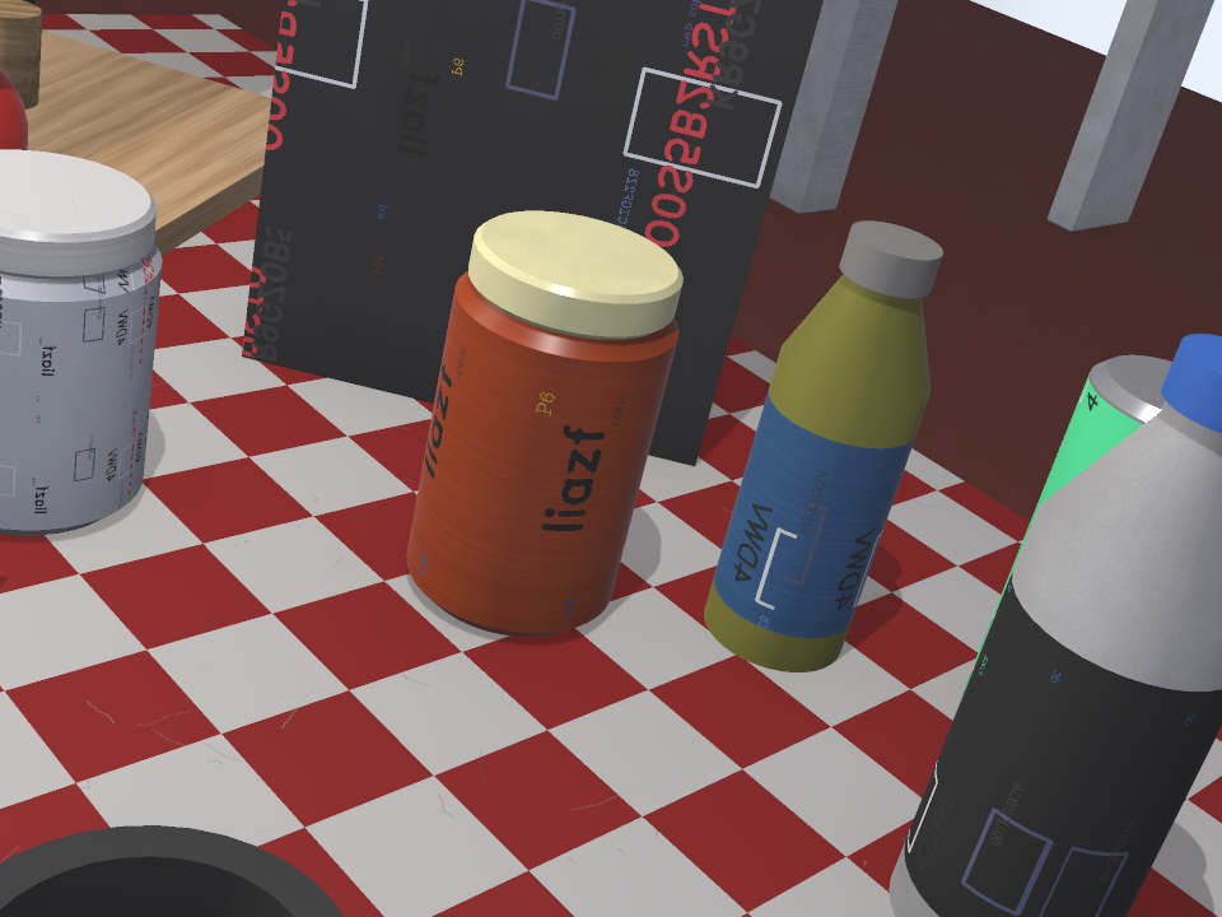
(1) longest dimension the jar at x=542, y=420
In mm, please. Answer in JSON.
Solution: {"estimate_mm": 138}
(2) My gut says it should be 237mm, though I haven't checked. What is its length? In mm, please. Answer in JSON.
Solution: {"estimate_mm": 138}
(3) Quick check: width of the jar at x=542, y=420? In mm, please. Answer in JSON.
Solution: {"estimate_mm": 70}
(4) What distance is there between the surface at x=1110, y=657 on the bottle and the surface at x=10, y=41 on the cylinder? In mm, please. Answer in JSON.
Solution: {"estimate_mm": 633}
